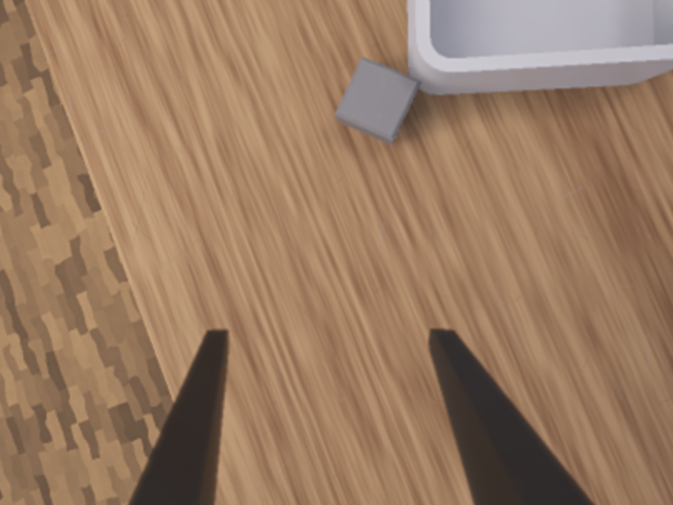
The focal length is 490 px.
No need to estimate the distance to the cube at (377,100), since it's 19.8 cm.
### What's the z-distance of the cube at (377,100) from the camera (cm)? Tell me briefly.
The depth at the cube at (377,100) is 19.8 cm.

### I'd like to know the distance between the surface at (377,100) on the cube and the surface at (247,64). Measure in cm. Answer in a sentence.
Measured point to point, the surface at (377,100) on the cube and the surface at (247,64) are 7.1 cm apart.

